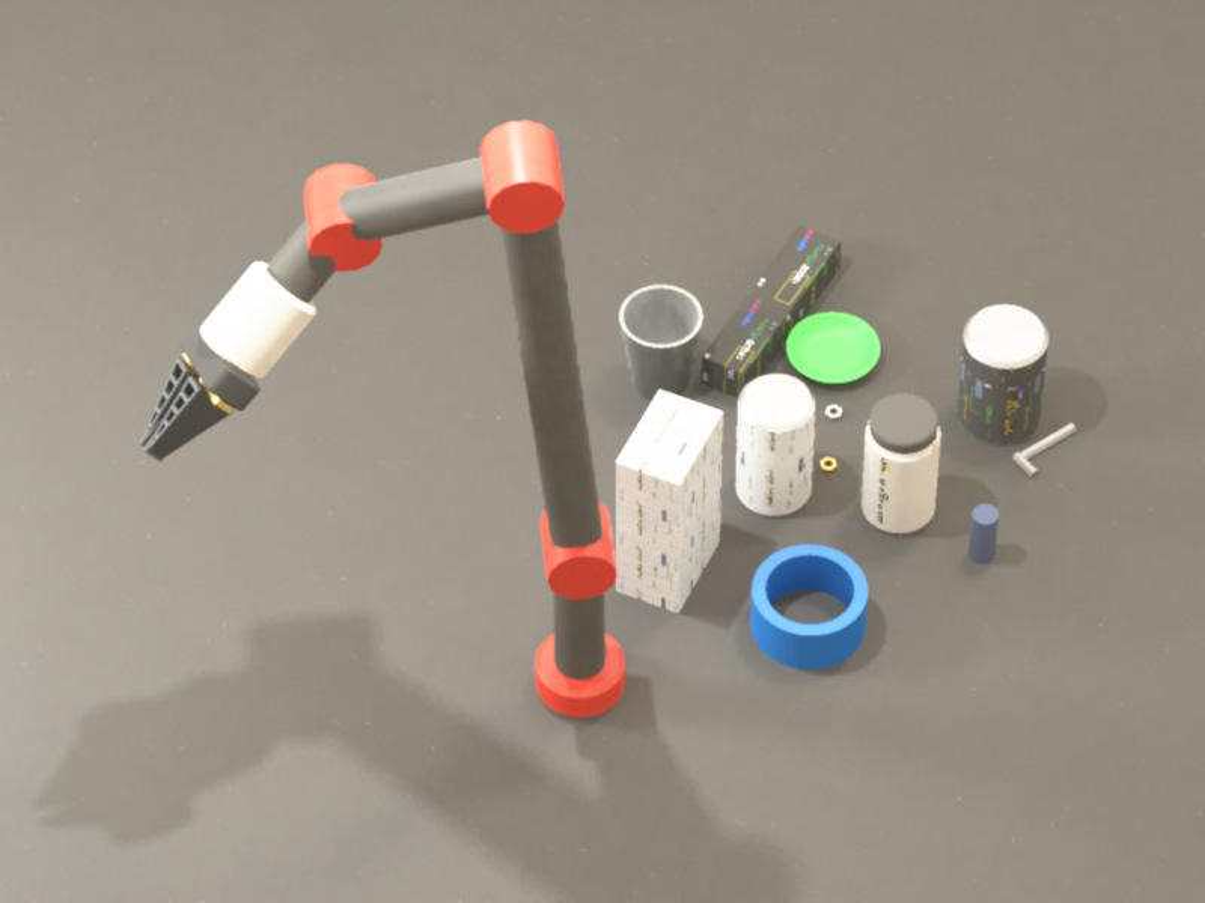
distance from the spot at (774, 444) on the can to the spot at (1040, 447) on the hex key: 0.27 m
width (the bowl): 0.08 m
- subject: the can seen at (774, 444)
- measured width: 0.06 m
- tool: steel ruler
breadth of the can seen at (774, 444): 0.06 m
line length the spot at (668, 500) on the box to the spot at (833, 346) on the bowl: 0.34 m
